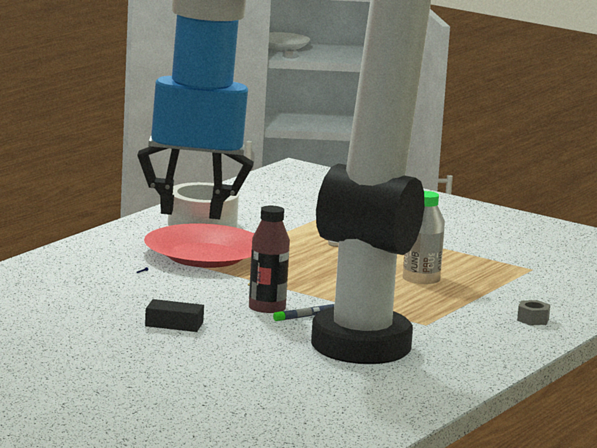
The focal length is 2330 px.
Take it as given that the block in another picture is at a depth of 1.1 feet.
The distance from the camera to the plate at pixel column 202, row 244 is 10.5 feet.
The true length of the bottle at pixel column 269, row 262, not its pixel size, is 0.5 feet.
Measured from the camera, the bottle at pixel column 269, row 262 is 9.6 feet away.
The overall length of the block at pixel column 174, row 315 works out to 0.2 feet.
